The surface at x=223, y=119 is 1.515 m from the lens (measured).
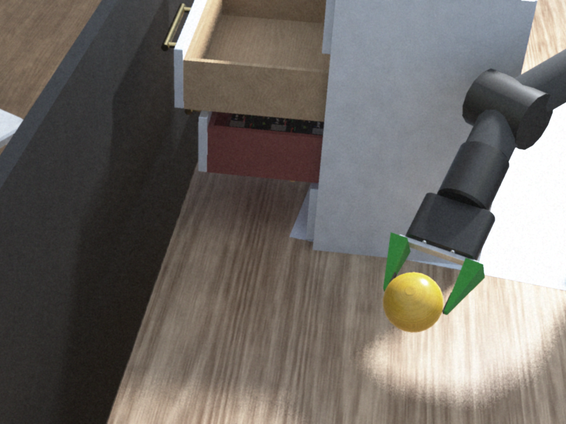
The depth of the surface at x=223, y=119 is 1.515 m.
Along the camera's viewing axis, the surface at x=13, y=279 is 1.012 m out.
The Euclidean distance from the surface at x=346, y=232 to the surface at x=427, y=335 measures 0.208 m.
